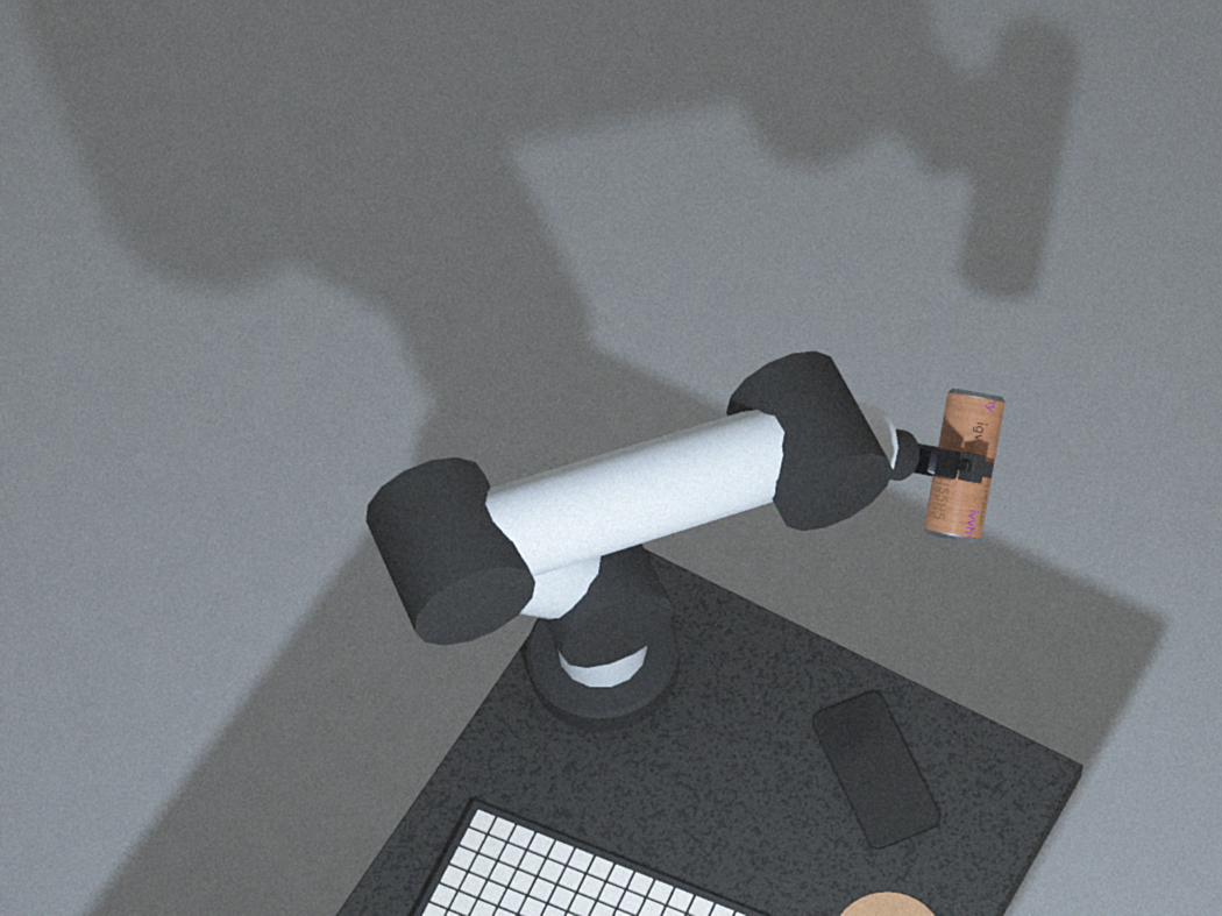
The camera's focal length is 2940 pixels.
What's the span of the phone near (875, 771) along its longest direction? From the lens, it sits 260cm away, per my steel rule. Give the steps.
Depth = 260.0 cm (as stated)
Endpoints: (844, 702), (908, 837)
Apparent size = sqrt((908 - 844)**2 + (837 - 702)**2) = 149 px
Physical size = depth * apparent size / focal length = 260.0 * 149 / 2940 = 13.2 cm
